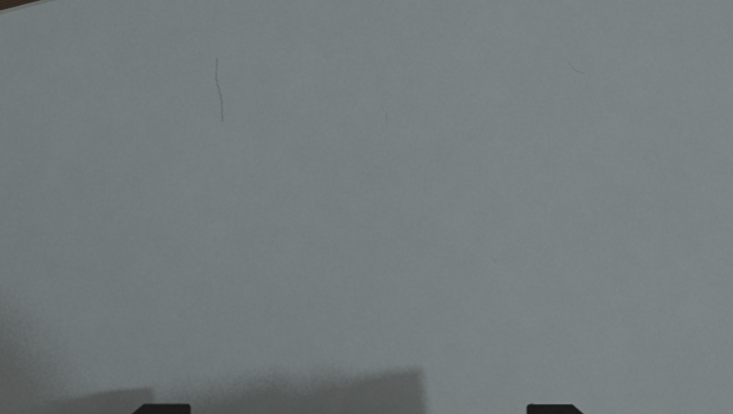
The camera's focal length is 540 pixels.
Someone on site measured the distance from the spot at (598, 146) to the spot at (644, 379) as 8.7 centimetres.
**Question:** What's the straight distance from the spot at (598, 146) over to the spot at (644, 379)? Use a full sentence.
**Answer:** A straight line from the spot at (598, 146) to the spot at (644, 379) would be 8.7 centimetres long.

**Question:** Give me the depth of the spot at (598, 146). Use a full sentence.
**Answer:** The depth of the spot at (598, 146) is 20.4 centimetres.

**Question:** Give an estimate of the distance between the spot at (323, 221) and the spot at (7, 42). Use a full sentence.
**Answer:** A straight line from the spot at (323, 221) to the spot at (7, 42) would be 10.1 centimetres long.

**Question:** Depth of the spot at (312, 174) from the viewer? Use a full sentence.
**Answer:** In camera coordinates, the spot at (312, 174) has a depth of 17 centimetres.

